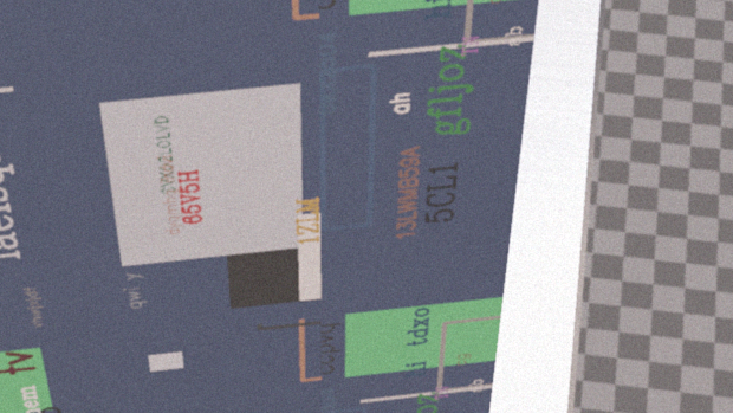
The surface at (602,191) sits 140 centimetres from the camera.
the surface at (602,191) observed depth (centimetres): 140
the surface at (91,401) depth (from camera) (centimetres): 50
